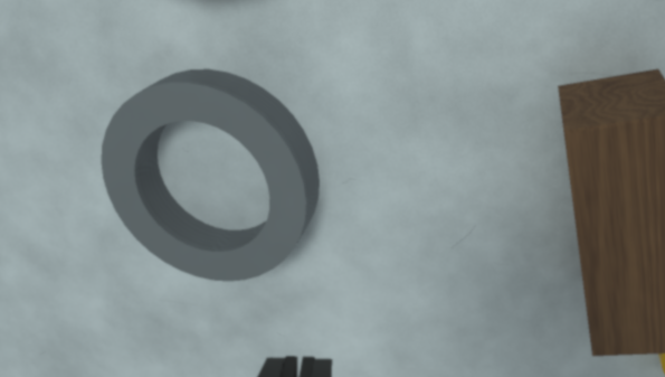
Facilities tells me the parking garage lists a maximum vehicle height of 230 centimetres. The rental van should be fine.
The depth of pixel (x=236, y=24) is 31.2 centimetres.
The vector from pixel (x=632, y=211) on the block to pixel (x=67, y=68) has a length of 29.2 centimetres.
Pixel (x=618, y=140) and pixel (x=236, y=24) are 18.5 centimetres apart.
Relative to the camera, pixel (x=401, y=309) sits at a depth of 36.2 centimetres.
